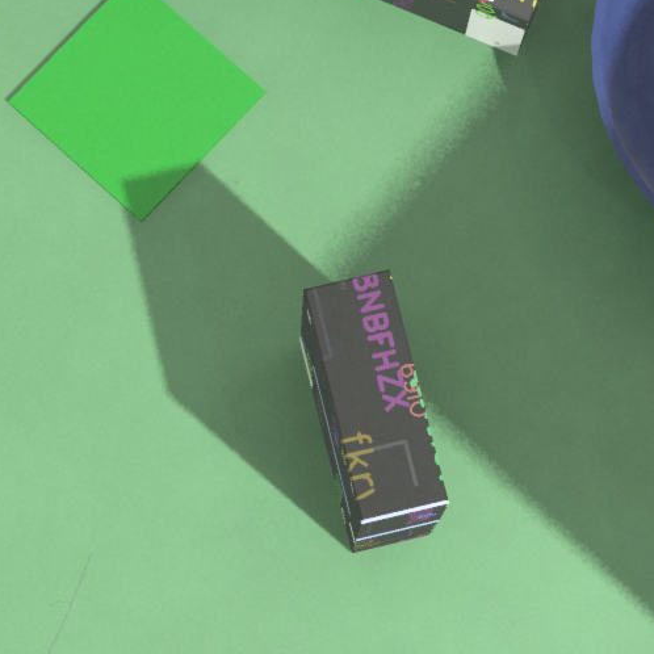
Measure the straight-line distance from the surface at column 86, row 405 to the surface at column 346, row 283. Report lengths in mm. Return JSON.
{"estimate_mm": 126}
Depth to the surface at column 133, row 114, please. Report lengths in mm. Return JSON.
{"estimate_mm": 834}
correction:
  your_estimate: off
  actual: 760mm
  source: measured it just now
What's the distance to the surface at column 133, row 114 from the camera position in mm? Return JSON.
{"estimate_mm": 760}
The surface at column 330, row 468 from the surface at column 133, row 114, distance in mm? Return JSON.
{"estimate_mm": 134}
